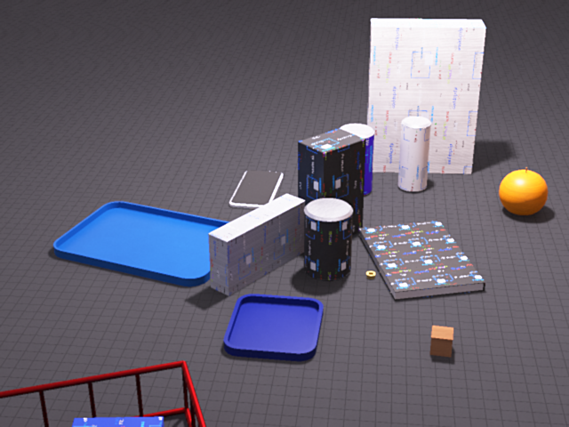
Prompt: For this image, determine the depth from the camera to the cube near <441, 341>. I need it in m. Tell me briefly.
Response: About 1.177 m from the camera.

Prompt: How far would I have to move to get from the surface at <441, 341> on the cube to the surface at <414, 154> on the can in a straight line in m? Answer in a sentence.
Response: My estimate is 0.508 m.

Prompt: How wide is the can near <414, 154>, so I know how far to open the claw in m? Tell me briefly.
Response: 0.05 m, roughly.

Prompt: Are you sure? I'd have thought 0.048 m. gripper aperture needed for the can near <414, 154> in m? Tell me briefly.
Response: 0.05 m wide.

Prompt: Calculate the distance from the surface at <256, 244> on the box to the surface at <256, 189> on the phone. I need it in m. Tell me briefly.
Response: Around 0.313 m.

